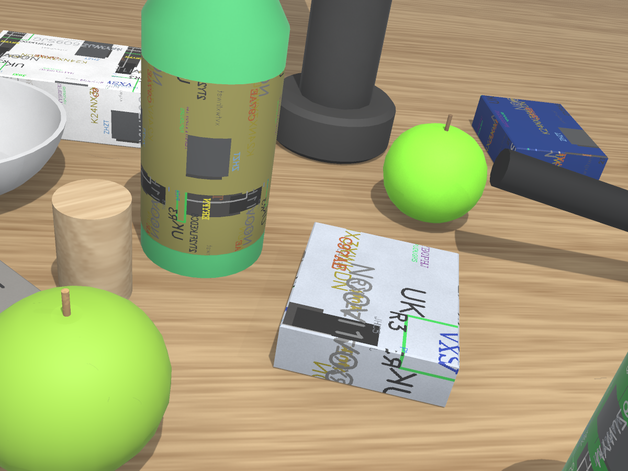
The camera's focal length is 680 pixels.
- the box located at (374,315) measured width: 79 millimetres
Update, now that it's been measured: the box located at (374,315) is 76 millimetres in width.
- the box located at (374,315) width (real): 76 millimetres
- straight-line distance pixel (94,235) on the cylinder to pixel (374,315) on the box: 125 millimetres
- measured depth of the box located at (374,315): 299 millimetres
